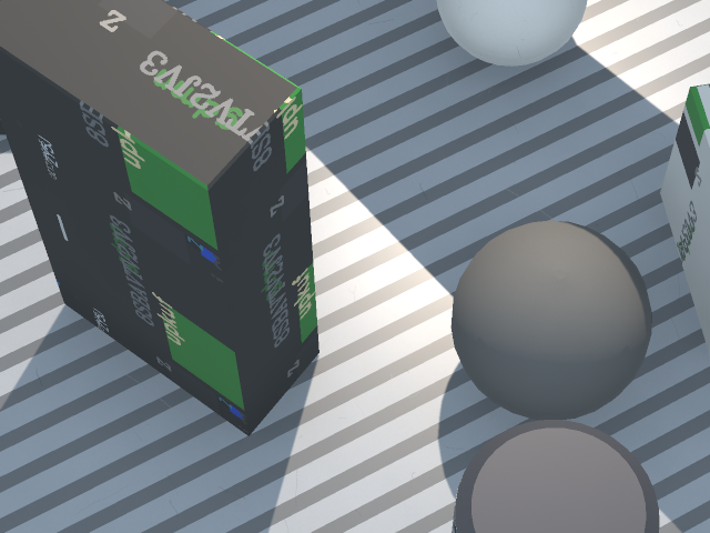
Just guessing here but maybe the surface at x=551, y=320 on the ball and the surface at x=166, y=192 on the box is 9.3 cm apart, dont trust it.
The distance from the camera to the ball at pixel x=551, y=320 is 56.2 cm.
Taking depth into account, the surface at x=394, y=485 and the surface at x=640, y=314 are 10.2 cm apart.
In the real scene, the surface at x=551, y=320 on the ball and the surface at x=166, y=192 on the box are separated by 14.2 cm, point to point.
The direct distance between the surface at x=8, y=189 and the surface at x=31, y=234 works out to 2.2 cm.
